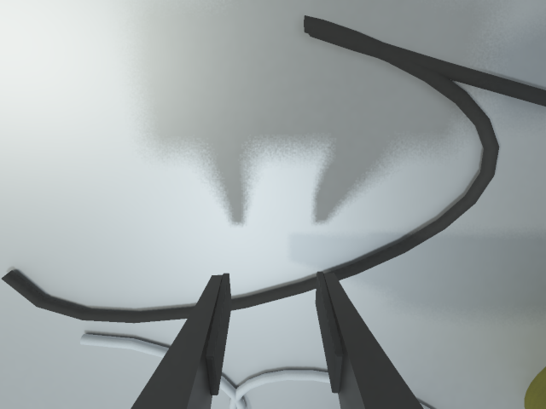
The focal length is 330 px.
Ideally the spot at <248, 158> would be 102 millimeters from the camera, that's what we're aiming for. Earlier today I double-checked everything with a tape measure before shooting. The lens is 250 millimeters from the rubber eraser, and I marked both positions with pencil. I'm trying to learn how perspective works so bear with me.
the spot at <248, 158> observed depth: 135 millimeters.
